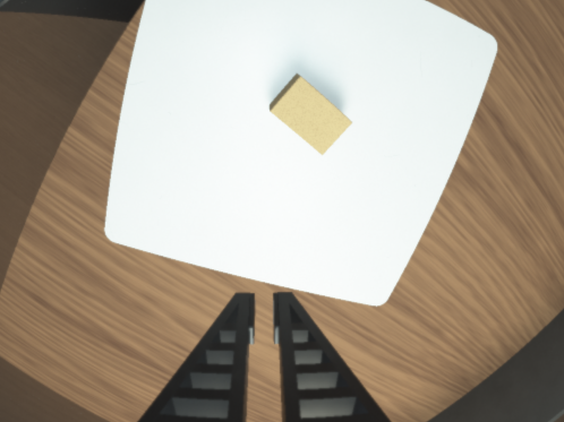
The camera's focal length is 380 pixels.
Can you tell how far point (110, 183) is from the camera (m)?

roughly 0.405 metres

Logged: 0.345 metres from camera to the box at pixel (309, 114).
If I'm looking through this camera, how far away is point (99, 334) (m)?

roughly 0.503 metres

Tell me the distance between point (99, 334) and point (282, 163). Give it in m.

roughly 0.378 metres

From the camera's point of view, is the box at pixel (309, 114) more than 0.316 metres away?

yes

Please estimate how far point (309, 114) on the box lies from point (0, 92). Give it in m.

roughly 1.254 metres

